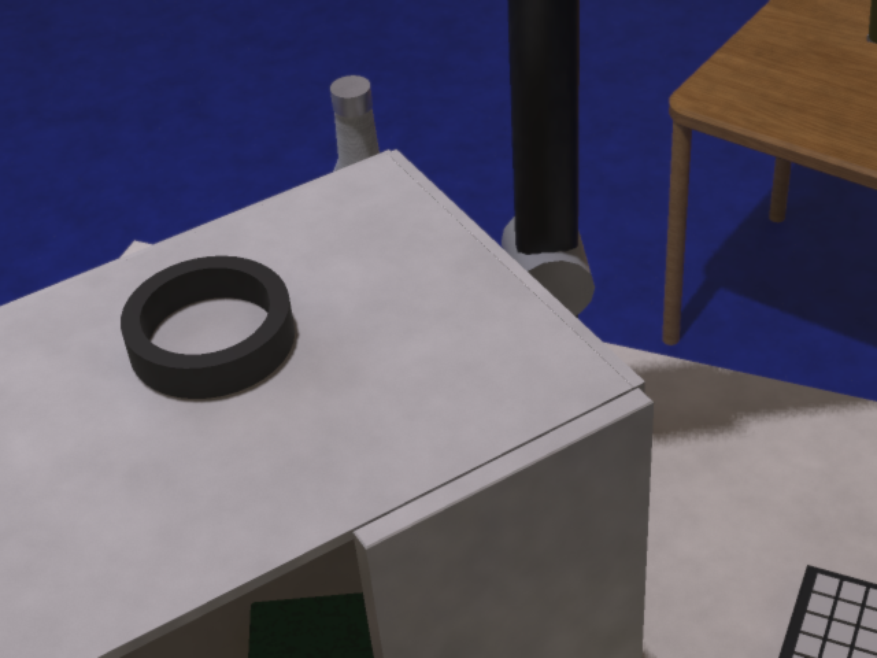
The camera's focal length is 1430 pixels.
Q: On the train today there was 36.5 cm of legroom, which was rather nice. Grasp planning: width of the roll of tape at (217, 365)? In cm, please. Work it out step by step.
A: Depth ≈ 82.3 cm
Edges: (126, 347), (290, 306)
Size in the image = √((290 - 126)² + (347 - 306)²) = 169 px
Actual size = depth × size in the image / focal length = 82.3 × 169 / 1430 = 9.7 cm
